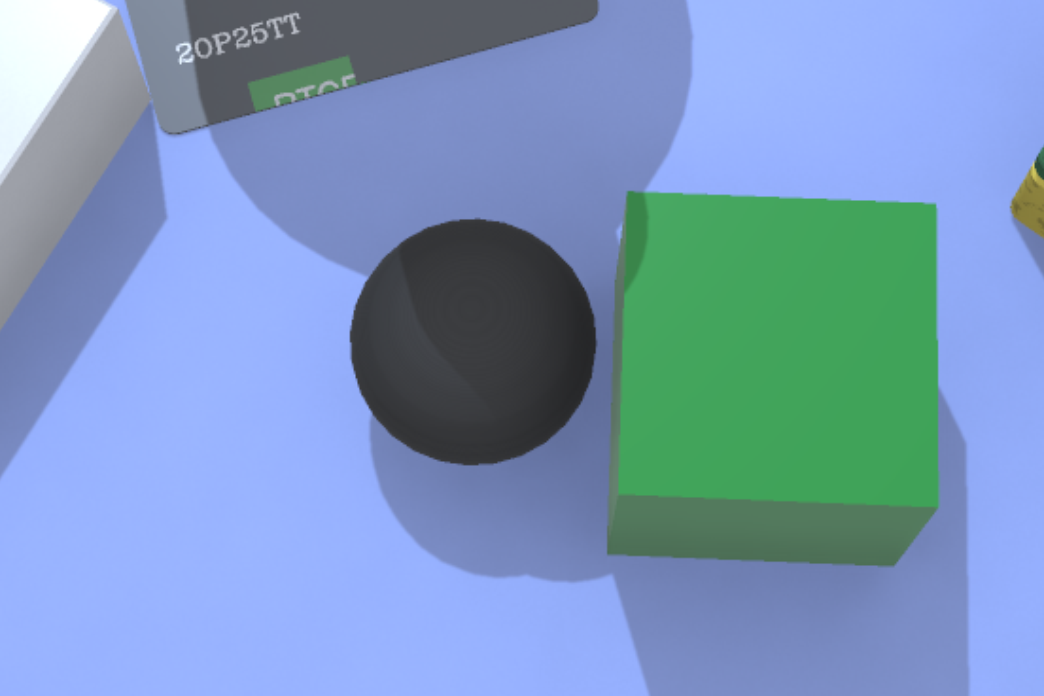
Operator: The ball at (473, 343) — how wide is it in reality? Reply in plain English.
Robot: The ball at (473, 343) has a width of 42 millimeters.
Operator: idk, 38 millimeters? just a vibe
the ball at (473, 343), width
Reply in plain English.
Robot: The ball at (473, 343) measures 42 millimeters across.
